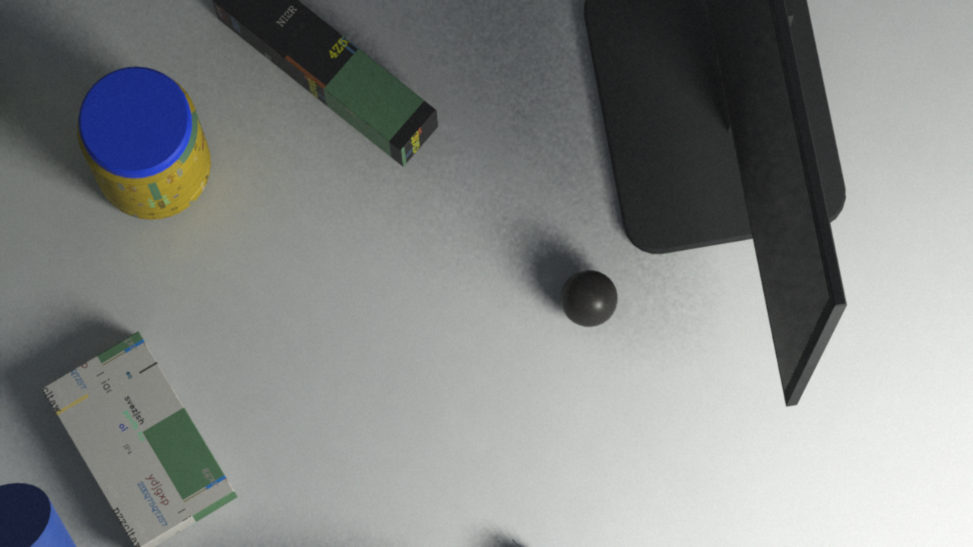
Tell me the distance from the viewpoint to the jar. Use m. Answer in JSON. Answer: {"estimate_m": 2.16}
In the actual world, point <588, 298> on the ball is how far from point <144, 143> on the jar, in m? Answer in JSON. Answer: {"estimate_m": 0.34}
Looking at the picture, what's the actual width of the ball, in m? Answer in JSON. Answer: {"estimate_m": 0.04}
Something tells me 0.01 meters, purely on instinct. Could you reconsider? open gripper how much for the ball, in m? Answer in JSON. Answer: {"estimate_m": 0.04}
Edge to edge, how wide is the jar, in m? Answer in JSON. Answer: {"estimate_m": 0.09}
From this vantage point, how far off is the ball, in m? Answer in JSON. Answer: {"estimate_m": 2.21}
